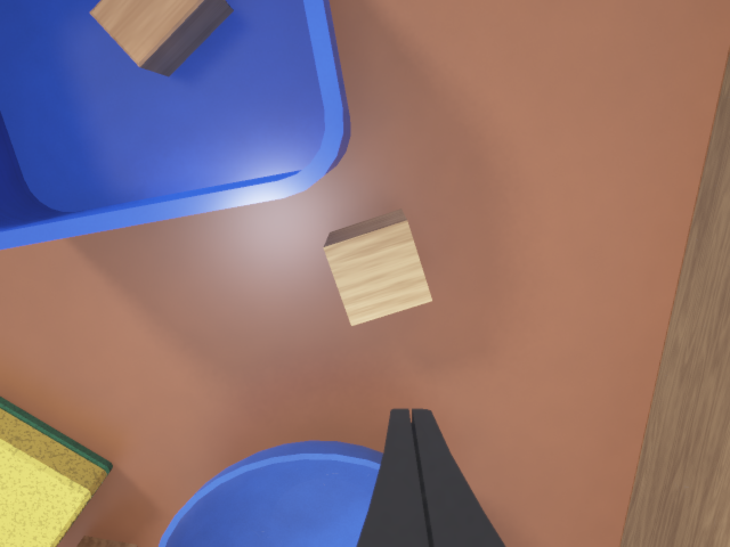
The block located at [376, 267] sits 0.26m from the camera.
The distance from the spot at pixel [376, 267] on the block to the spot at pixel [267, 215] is 0.081m.
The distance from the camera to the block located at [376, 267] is 0.26m.
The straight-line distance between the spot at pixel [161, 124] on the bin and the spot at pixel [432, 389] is 0.229m.
